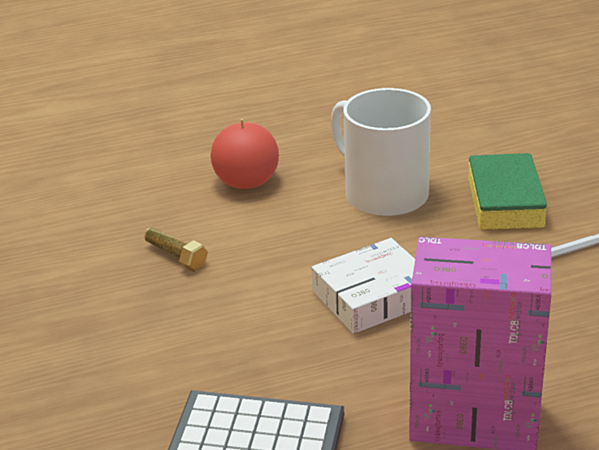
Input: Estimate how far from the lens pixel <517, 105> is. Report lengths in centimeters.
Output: 139.5
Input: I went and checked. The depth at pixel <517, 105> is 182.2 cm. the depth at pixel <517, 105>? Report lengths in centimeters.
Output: 182.2
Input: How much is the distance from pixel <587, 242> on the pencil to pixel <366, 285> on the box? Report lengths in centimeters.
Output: 30.3
